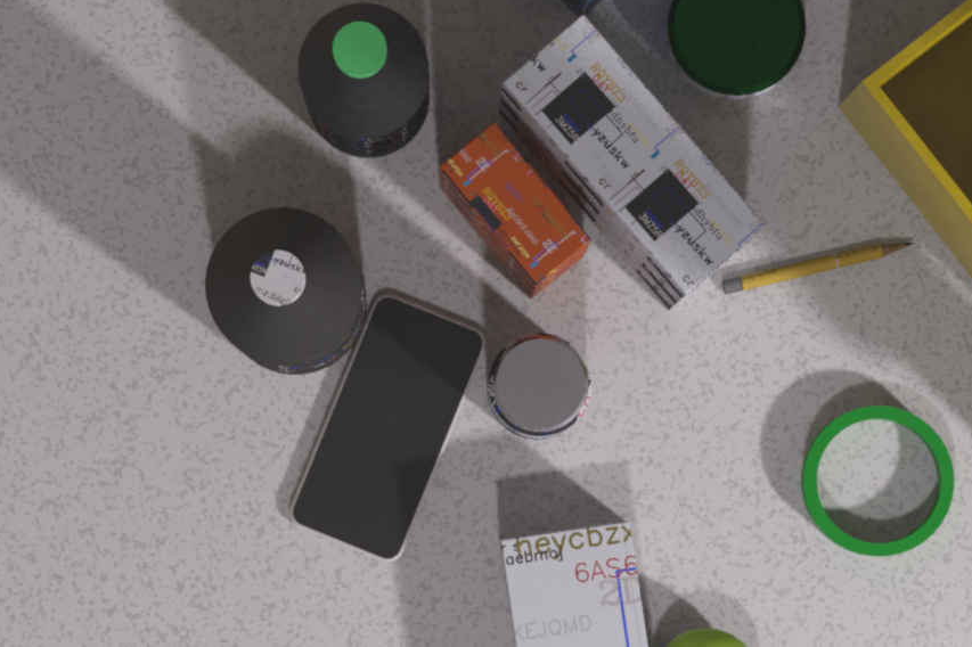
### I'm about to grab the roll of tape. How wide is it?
Roughly 0.3 feet.

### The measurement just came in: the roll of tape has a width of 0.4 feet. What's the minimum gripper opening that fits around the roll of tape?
0.4 feet.

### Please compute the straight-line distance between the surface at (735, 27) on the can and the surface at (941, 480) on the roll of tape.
Roughly 1.3 feet.

